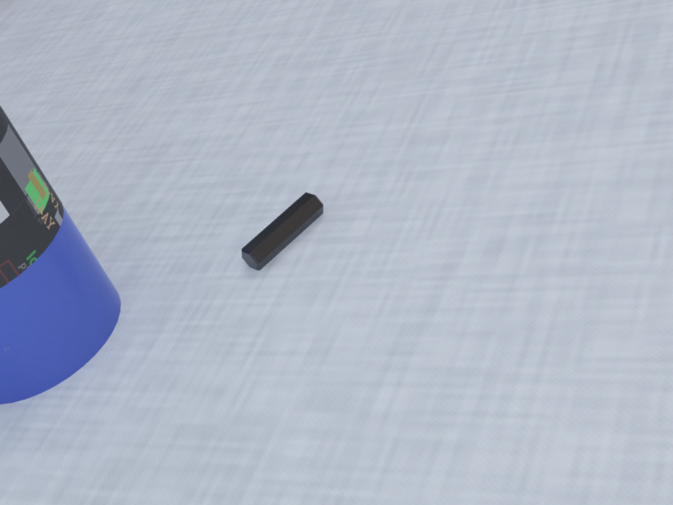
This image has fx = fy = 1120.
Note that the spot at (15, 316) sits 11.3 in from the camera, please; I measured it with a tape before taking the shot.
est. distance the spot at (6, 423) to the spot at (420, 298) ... 4.5 in
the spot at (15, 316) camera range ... 11.3 in
